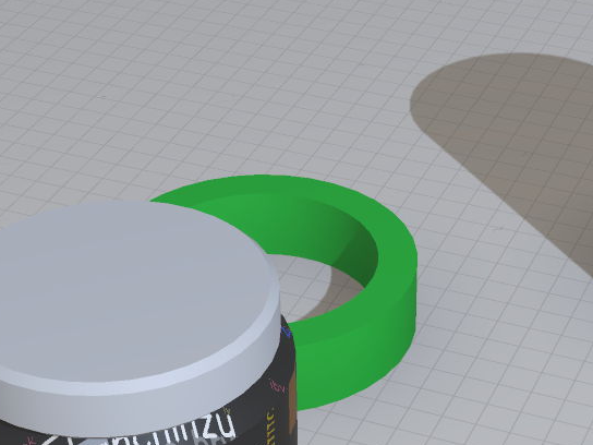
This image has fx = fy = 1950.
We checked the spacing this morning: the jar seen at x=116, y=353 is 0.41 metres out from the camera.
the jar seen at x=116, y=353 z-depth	0.41 metres.
